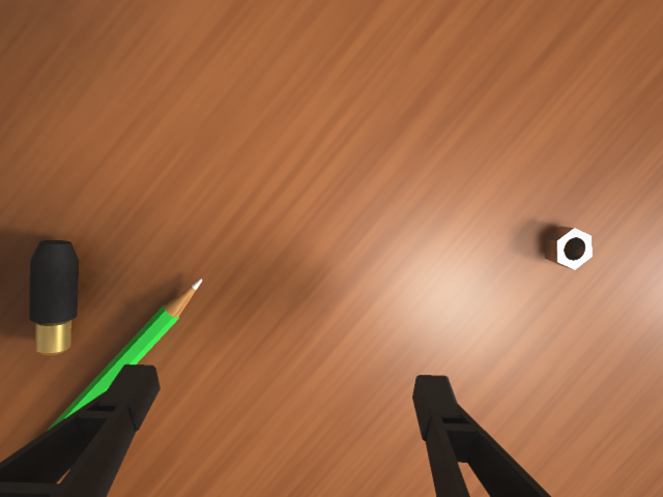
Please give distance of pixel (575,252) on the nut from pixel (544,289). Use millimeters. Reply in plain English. The direct distance between pixel (575,252) on the nut and pixel (544,289) works out to 21 mm.
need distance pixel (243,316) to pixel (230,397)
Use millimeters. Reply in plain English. In the real scene, pixel (243,316) and pixel (230,397) are separated by 37 mm, point to point.
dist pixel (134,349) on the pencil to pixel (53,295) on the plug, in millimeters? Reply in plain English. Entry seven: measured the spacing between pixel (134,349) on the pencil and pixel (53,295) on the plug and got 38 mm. The distance from pixel (134,349) on the pencil to pixel (53,295) on the plug is 38 mm.
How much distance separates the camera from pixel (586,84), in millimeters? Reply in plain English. The camera sees pixel (586,84) at a depth of 178 mm.
